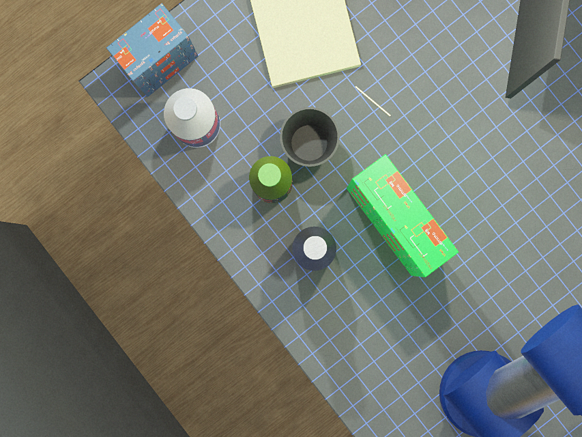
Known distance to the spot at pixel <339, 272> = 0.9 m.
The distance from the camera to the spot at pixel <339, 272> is 0.9 m.
